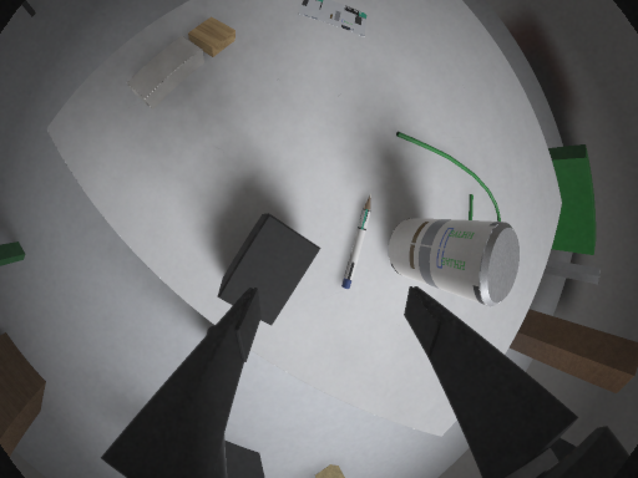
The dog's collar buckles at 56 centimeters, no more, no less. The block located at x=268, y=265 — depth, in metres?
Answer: ~0.151 metres
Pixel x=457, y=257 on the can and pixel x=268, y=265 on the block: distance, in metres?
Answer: ~0.135 metres
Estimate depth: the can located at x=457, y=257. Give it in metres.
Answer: ~0.152 metres
